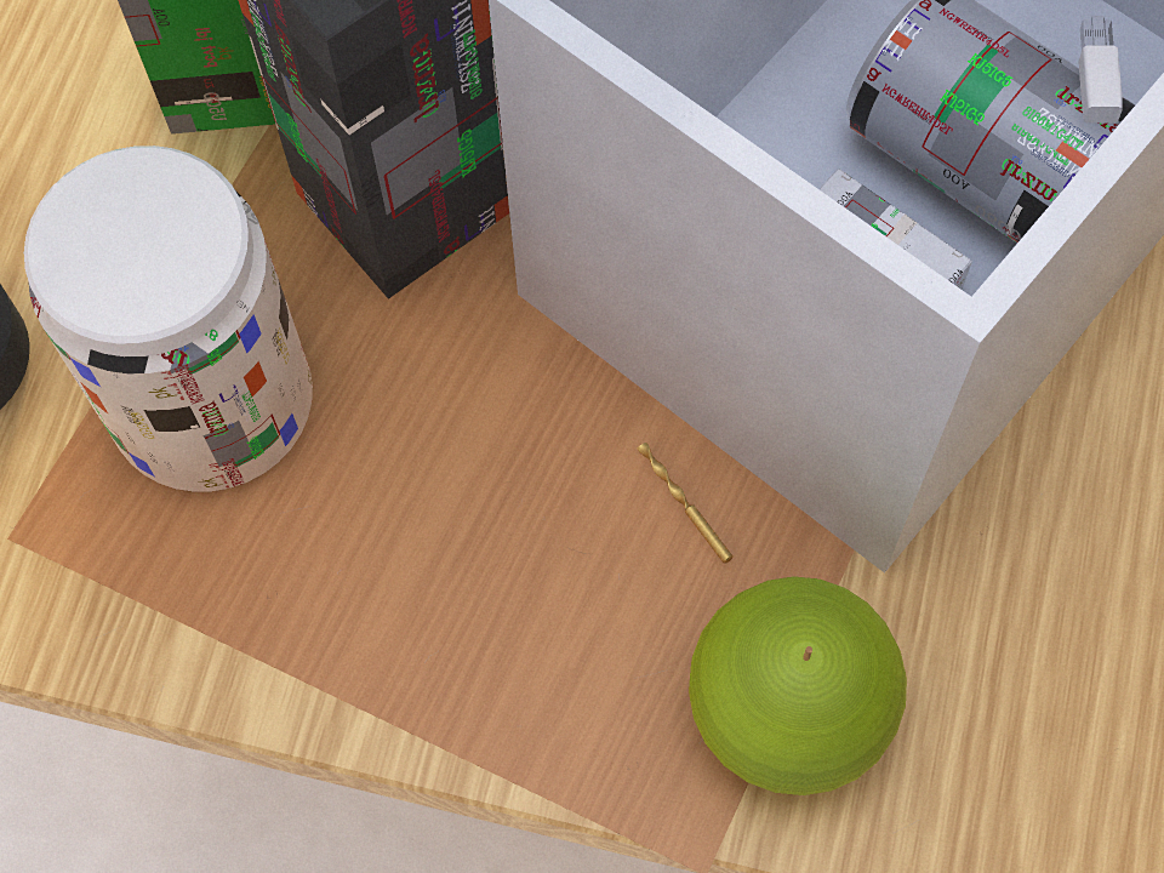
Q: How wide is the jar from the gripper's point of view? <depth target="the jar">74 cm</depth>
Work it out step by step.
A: Depth = 74.0 cm (as stated)
Edges: (76, 378), (270, 257)
Span in pixels = sqrt((270 - 76)^2 + (378 - 257)^2) = 229 px
Focal length ≈ 1910 px
Physical span = depth * span in pixels / focal length = 74.0 * 229 / 1910 = 8.9 cm
